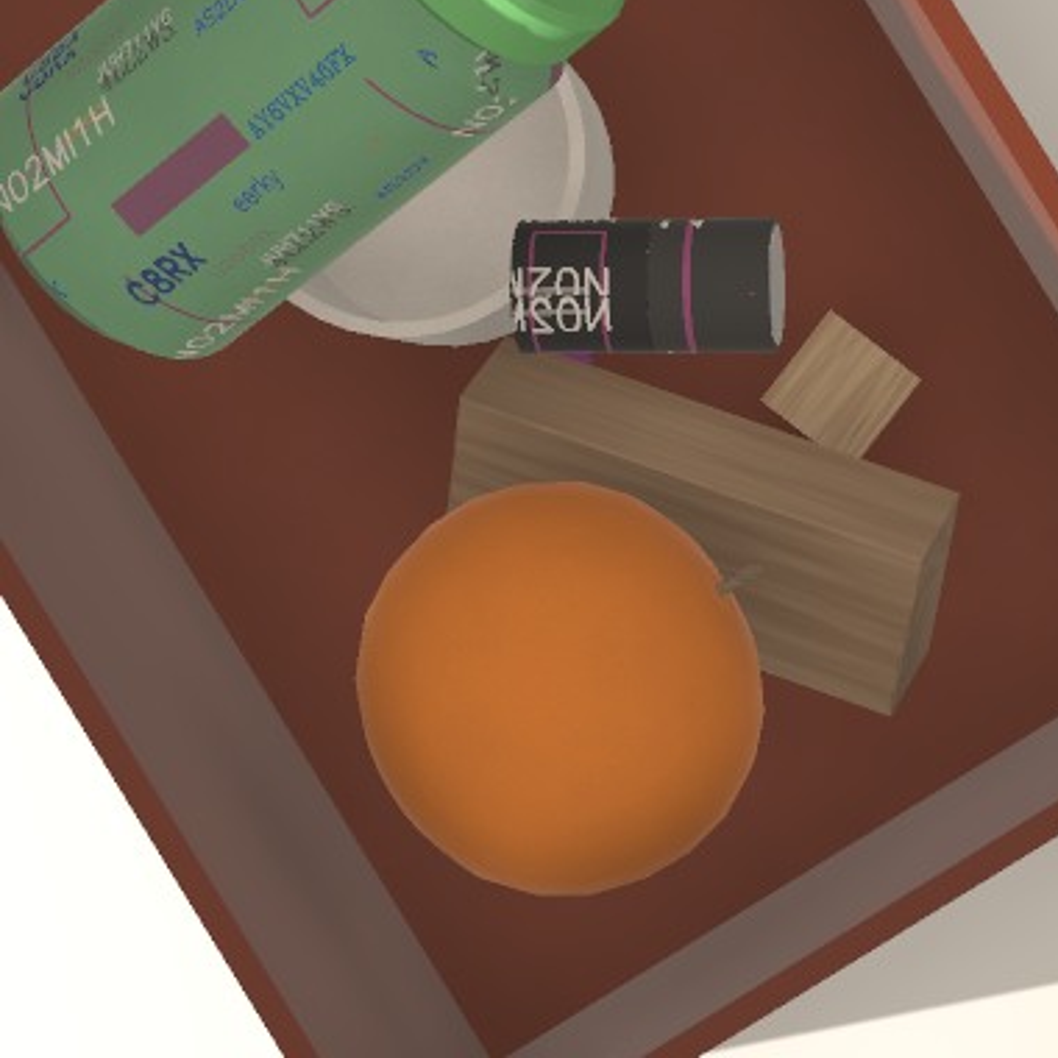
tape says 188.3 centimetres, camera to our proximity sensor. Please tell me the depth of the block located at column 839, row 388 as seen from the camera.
91.8 centimetres.
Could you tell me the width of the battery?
2.5 centimetres.
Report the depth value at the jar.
76.4 centimetres.
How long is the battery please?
5.2 centimetres.
